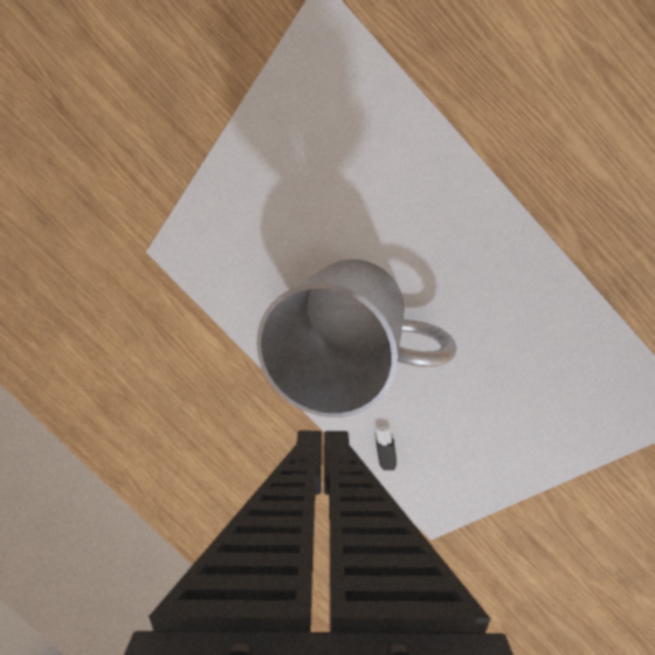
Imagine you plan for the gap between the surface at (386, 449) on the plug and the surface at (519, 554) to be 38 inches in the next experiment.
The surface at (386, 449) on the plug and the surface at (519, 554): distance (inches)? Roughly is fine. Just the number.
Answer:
7
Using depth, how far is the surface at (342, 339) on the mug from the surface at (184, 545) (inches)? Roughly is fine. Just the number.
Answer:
16
